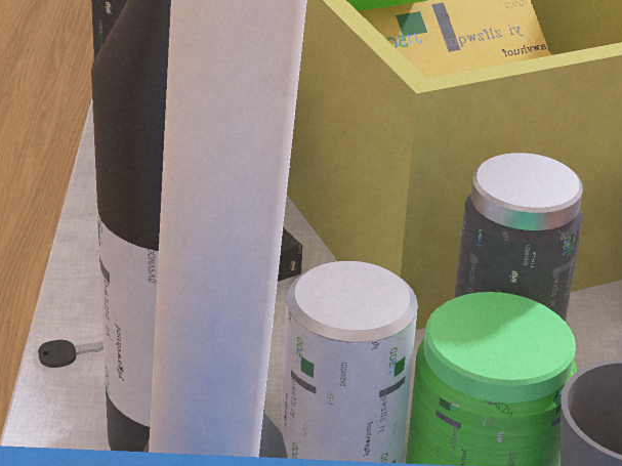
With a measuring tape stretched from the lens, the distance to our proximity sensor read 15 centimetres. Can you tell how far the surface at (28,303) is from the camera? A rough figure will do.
202 centimetres

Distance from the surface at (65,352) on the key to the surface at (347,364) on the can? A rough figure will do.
23 centimetres

